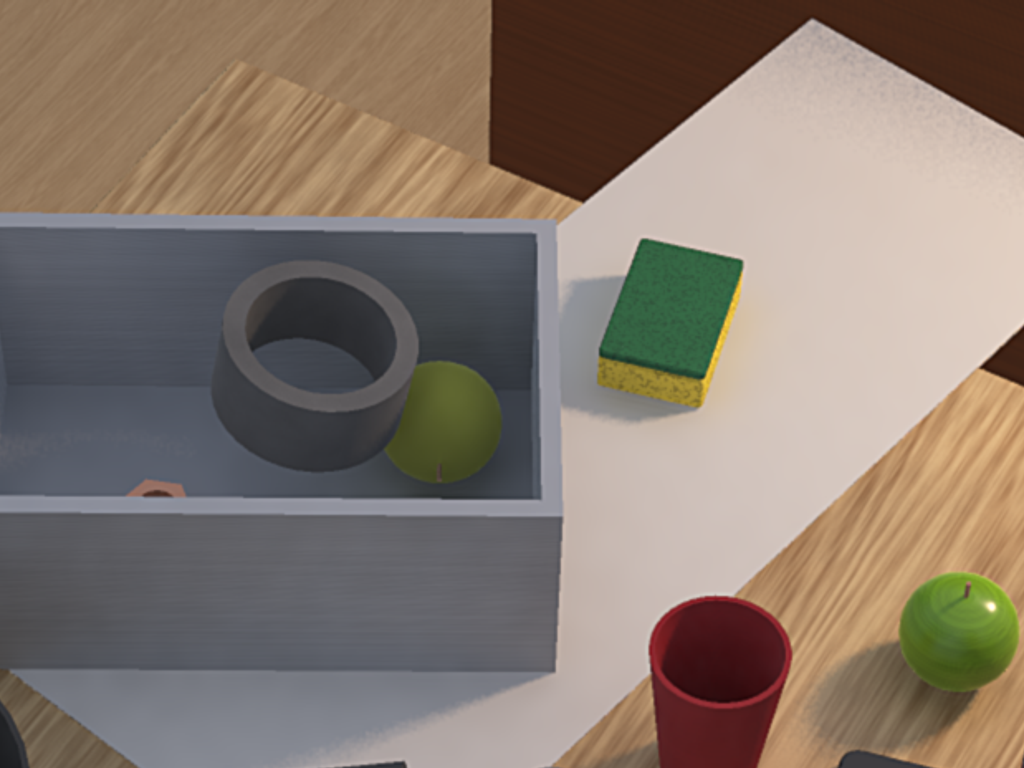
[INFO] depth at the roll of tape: 1.66 meters.
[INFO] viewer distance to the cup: 1.59 meters.
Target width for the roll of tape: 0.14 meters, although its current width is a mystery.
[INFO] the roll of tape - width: 0.1 meters.
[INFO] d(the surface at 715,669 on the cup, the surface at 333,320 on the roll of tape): 0.27 meters.
